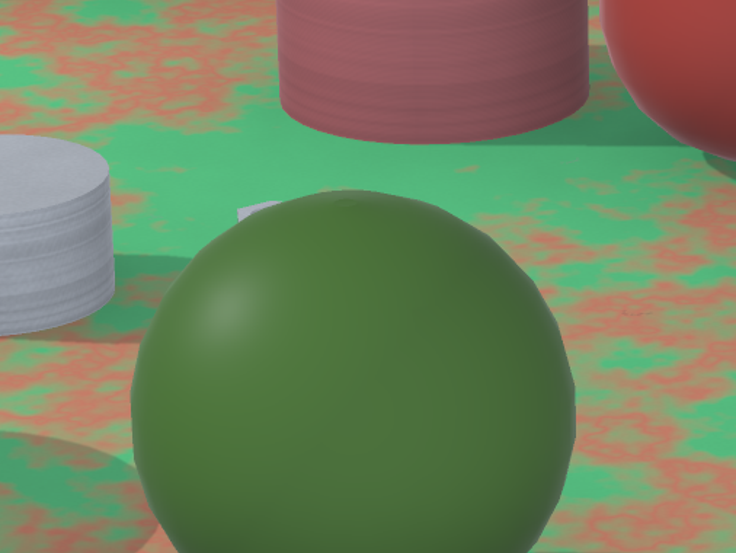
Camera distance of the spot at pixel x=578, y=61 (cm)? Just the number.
107
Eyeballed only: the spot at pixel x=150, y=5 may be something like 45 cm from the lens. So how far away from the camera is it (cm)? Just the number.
114
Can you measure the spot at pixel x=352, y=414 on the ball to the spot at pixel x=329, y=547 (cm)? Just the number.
2
